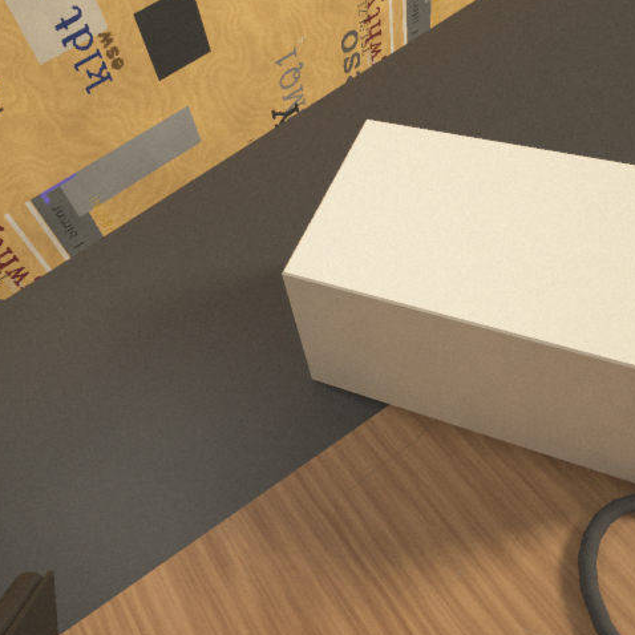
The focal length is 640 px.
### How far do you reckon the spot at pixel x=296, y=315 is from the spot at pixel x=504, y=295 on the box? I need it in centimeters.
8.3 centimeters.

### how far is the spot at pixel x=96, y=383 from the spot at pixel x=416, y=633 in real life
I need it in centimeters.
19 centimeters.

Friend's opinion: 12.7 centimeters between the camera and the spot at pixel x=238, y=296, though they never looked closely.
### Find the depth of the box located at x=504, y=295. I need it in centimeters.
22 centimeters.

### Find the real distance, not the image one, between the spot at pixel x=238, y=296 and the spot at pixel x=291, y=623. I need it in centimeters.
16.2 centimeters.

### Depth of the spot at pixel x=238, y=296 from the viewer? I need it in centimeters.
34.2 centimeters.

